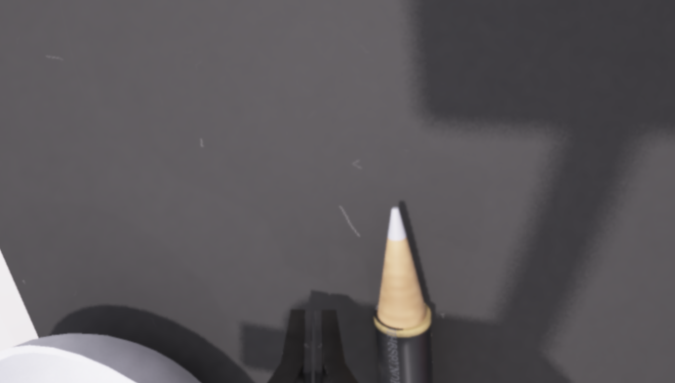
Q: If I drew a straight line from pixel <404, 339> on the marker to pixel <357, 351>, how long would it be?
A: 34 mm
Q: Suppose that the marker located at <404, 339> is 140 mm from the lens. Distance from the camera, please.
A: 140 mm
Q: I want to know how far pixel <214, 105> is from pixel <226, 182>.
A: 26 mm
